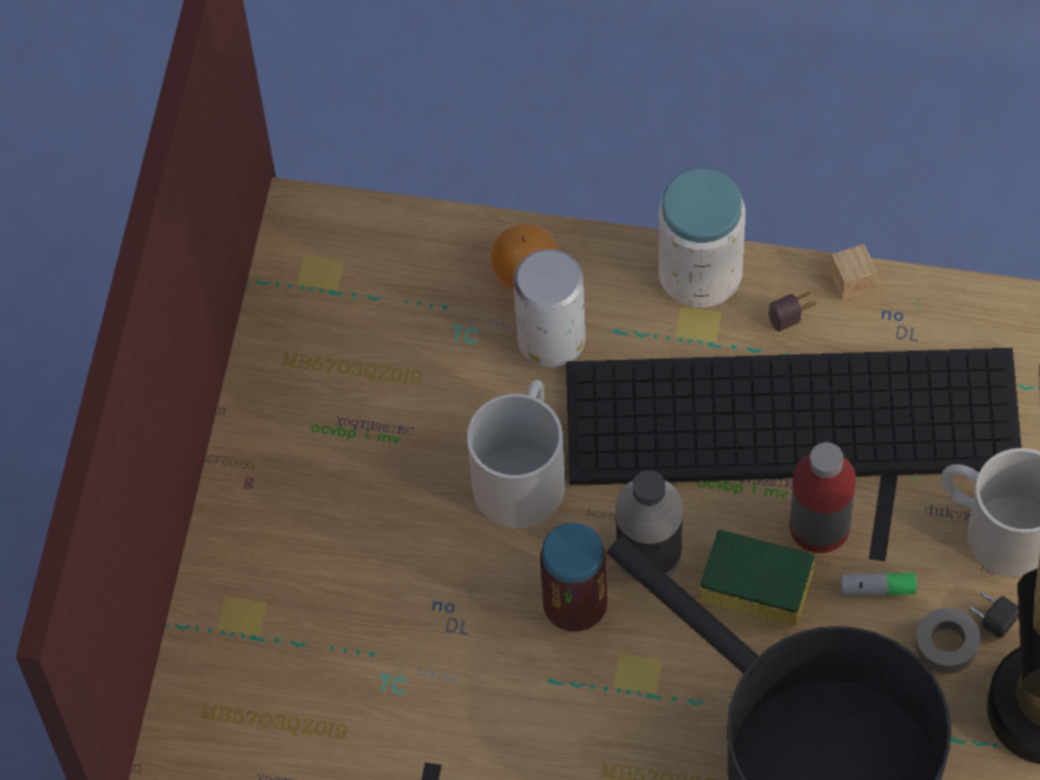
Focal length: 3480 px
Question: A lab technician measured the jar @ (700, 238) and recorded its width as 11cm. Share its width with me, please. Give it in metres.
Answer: 0.11 m

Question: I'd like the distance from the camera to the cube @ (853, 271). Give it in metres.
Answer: 4.62 m

